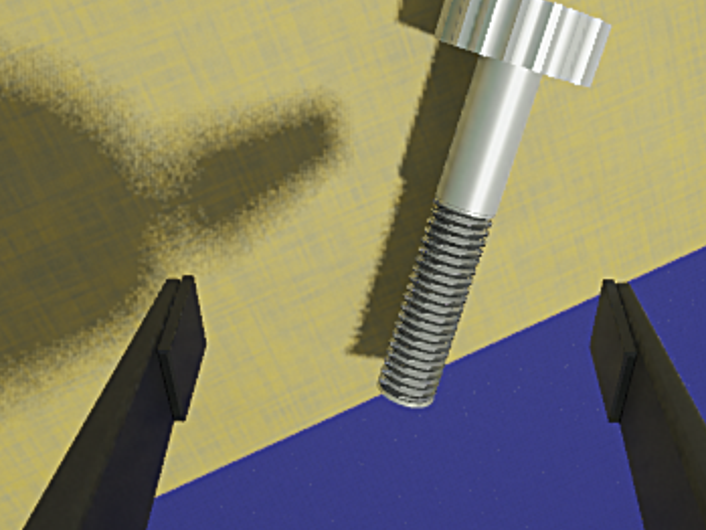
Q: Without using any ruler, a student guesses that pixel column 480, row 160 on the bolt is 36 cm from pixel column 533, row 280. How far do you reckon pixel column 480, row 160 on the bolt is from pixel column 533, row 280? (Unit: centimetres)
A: 7.3 cm
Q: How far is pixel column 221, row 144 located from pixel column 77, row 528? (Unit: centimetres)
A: 15.9 cm
